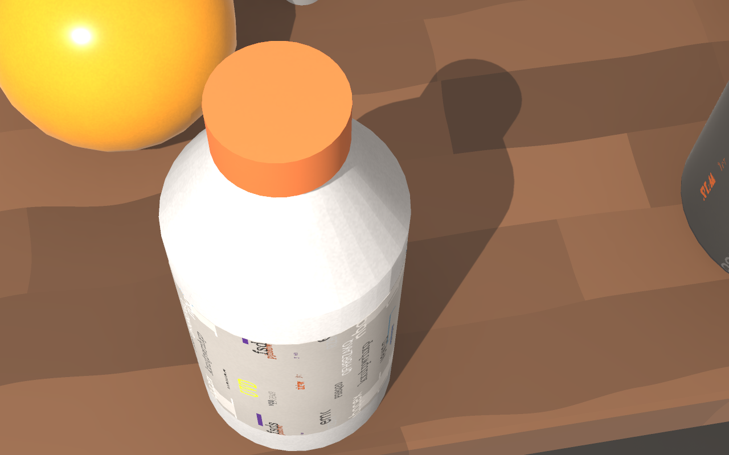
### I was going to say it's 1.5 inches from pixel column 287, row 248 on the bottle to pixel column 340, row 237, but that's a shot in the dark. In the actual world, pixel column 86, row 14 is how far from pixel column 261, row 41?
3.7 inches

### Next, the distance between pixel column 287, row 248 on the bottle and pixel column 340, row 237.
0.5 inches

